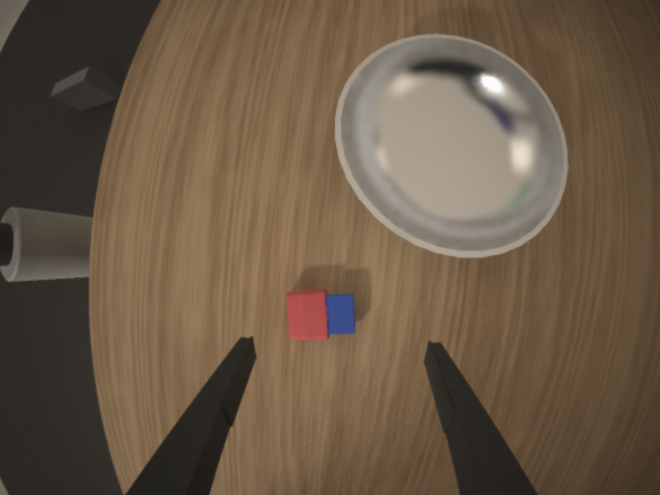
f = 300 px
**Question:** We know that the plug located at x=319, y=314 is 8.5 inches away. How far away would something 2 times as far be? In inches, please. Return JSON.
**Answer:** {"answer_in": 17}

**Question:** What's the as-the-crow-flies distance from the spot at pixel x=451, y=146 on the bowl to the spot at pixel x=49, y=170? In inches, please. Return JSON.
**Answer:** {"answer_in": 90.8}

